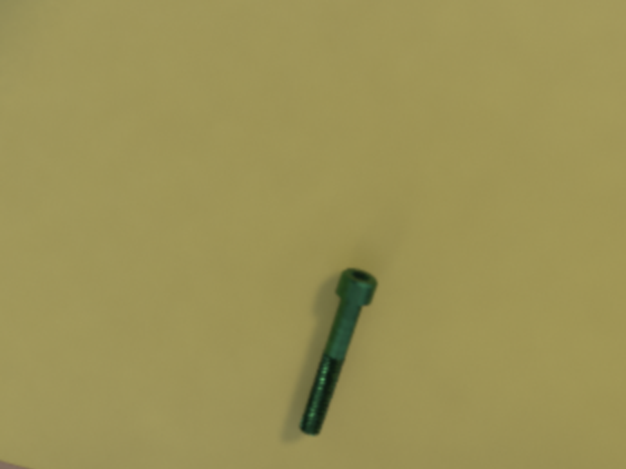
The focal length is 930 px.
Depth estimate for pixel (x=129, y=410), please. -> 7.8 inches
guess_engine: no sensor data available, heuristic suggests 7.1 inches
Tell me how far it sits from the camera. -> 7.8 inches
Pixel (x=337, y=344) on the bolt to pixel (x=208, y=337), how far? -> 1.1 inches
